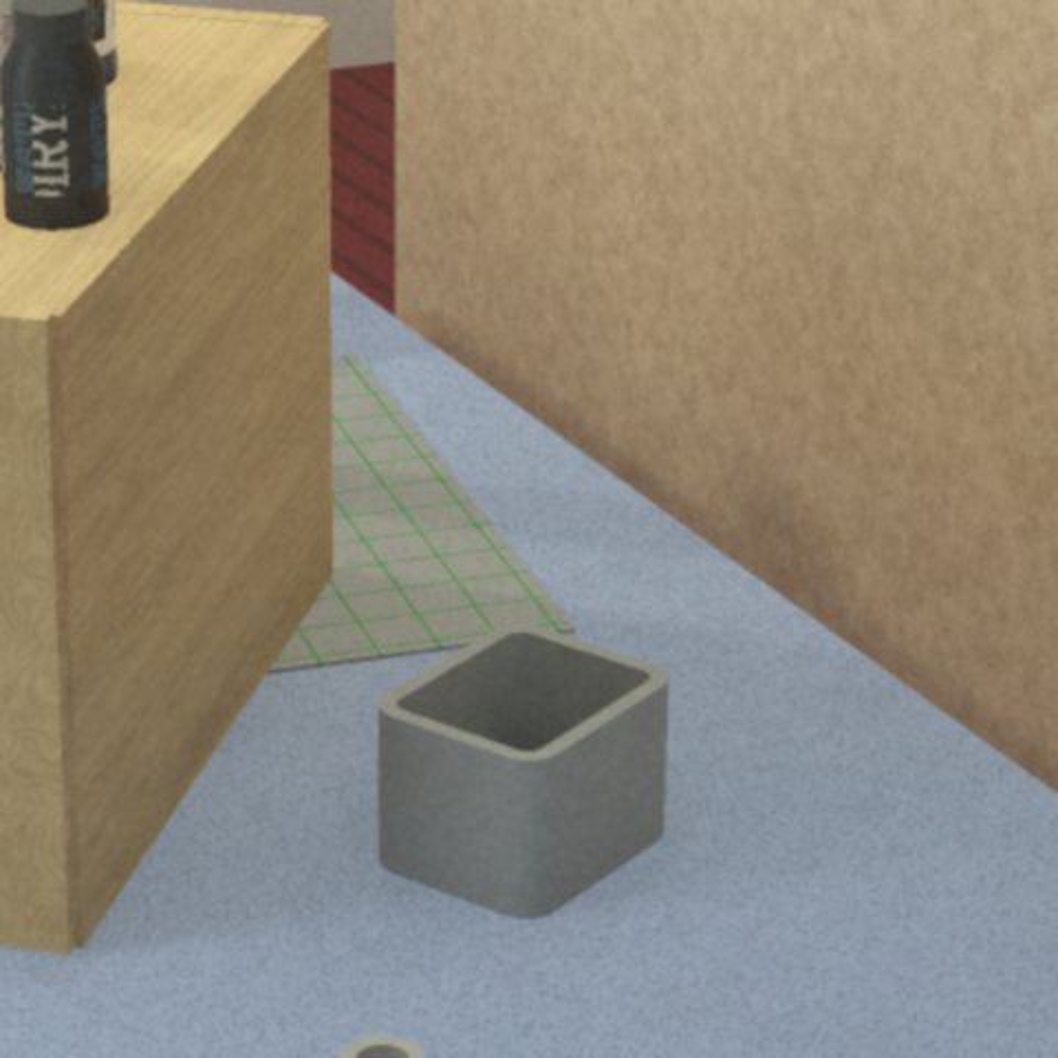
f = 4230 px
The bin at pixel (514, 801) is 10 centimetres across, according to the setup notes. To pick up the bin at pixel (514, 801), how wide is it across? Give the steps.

True size = 10.0 cm, as given
No estimate is needed, so the answer is 10.0 cm.
